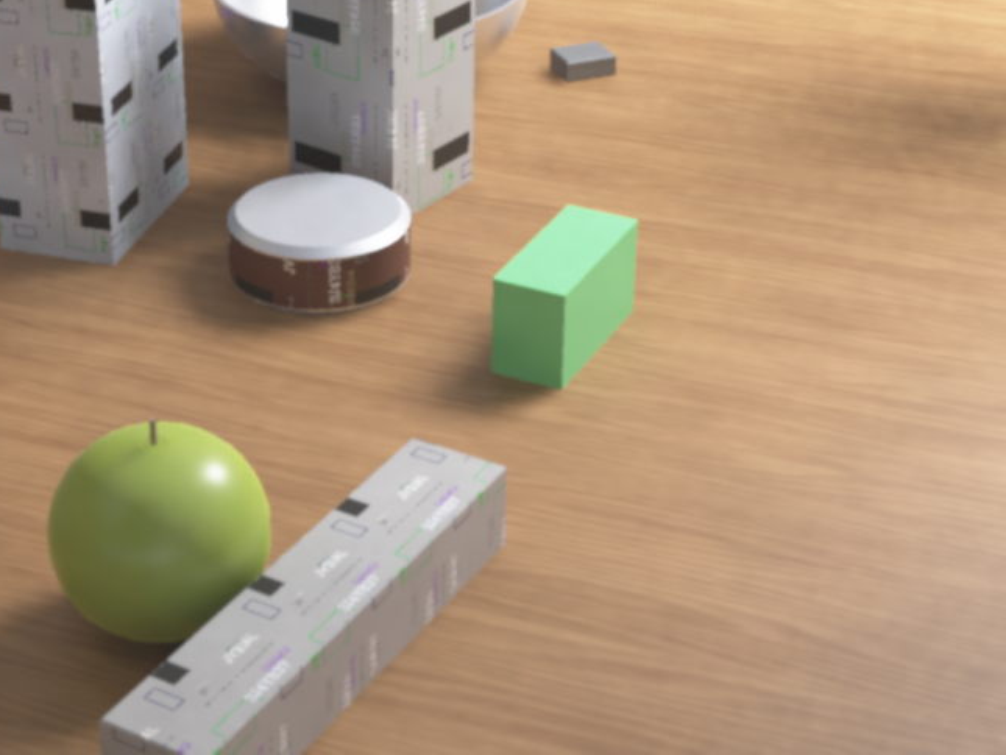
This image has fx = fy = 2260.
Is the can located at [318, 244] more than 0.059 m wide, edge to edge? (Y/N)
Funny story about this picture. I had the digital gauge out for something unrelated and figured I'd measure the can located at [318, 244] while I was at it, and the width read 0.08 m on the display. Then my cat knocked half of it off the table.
Y.
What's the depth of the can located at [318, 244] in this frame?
0.984 m.
